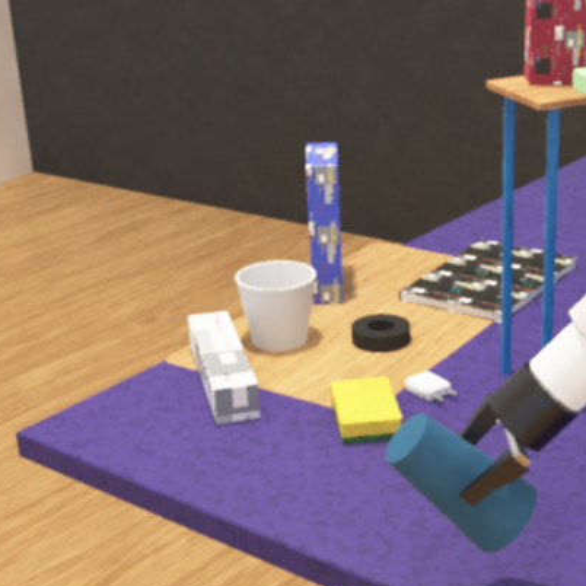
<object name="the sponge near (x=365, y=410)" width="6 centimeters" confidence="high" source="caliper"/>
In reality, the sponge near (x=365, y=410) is 6 centimeters wide.
